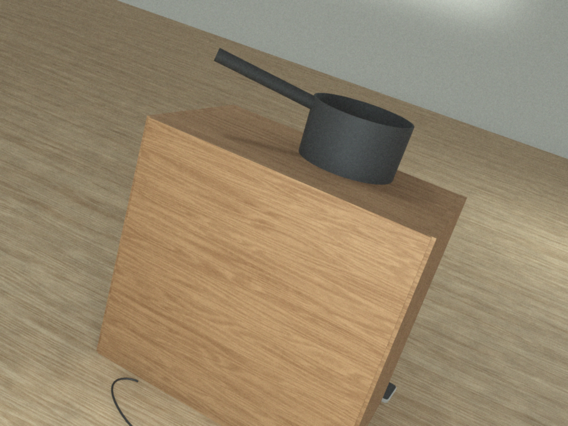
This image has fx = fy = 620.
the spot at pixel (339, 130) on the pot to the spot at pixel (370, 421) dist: 559 mm
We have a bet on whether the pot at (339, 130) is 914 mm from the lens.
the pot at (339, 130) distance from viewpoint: 942 mm
